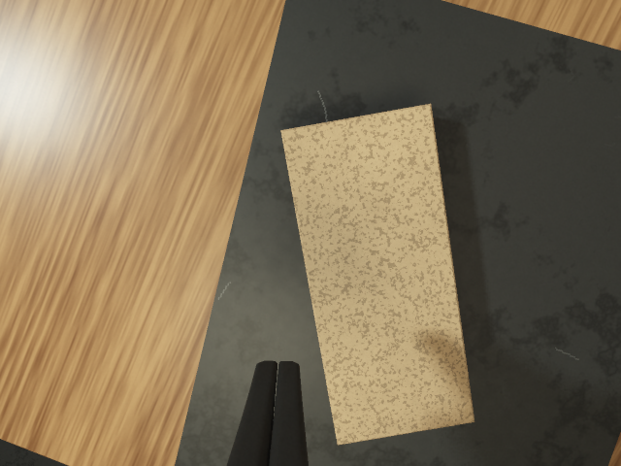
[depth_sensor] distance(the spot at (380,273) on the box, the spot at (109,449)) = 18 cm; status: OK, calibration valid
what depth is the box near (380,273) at 21.7 cm
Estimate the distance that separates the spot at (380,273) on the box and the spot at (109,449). 18 cm
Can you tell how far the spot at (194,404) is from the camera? 26.1 cm
